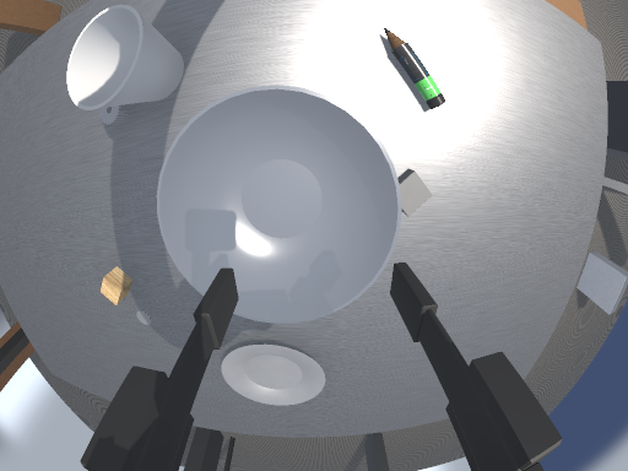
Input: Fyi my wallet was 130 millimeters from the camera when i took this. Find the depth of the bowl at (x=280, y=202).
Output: 243 millimeters
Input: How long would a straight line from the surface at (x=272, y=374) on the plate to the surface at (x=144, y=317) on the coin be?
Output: 206 millimeters
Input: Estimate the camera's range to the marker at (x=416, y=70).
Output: 184 millimeters
